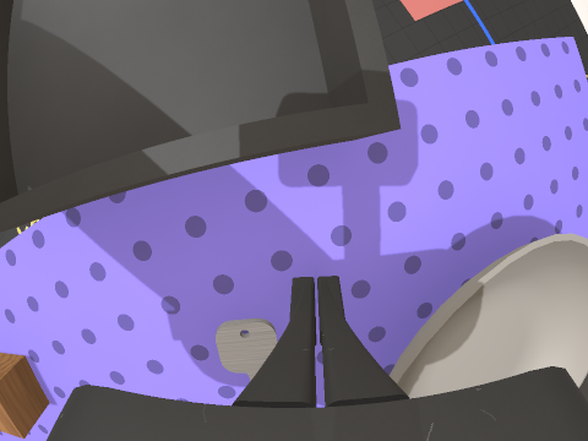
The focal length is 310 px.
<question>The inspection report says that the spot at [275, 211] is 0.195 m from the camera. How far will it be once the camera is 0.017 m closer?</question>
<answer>0.178 m</answer>
